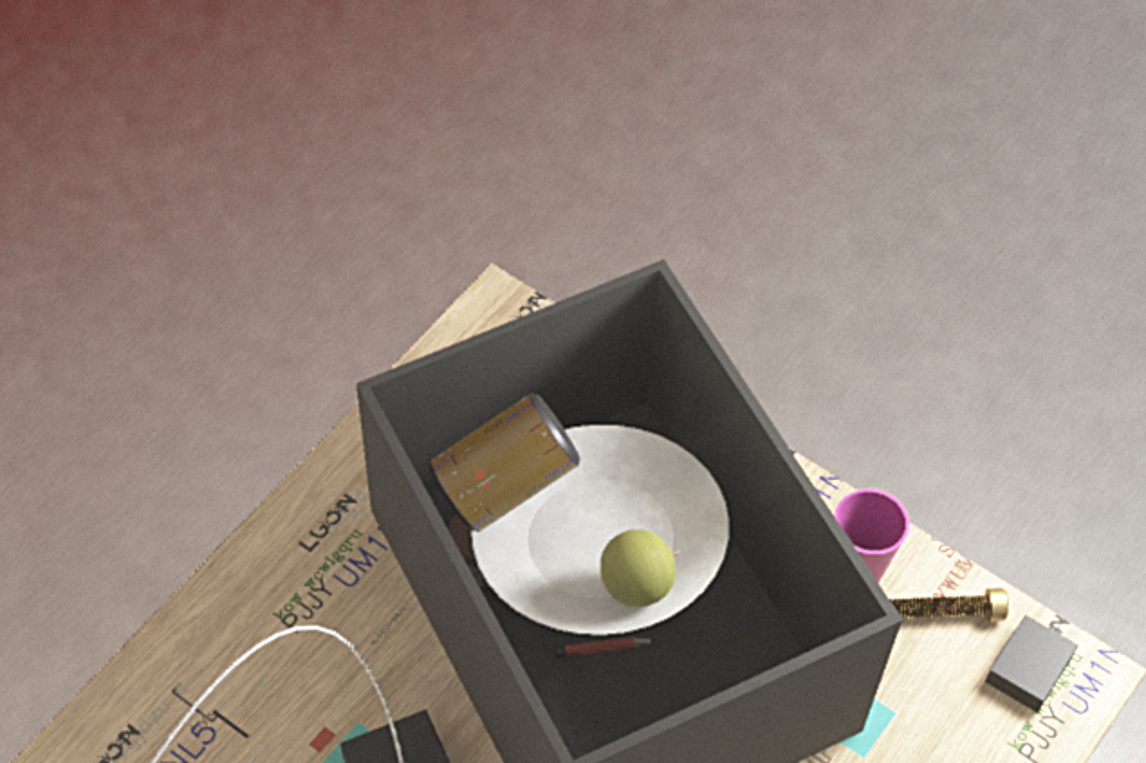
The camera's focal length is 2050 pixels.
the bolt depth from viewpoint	1.86m.
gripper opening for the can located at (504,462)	0.07m.
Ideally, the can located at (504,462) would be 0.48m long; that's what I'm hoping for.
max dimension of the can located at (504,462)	0.11m.
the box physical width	0.06m.
